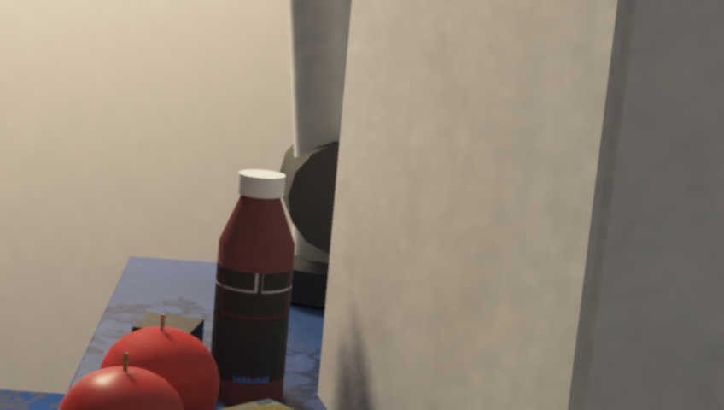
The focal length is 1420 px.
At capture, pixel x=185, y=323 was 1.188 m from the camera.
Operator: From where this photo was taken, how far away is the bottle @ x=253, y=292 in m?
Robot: 1.126
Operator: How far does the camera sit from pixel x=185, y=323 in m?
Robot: 1.188
